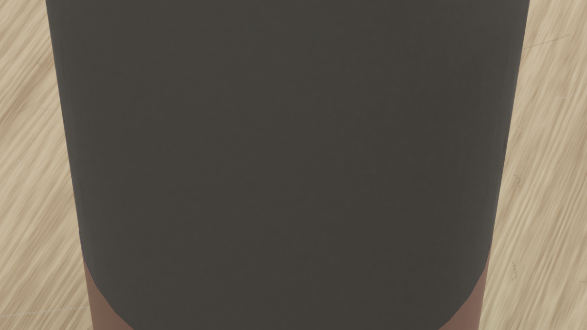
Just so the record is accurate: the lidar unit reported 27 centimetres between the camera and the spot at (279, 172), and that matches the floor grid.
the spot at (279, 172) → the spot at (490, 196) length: 5.9 centimetres
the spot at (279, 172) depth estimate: 27 centimetres
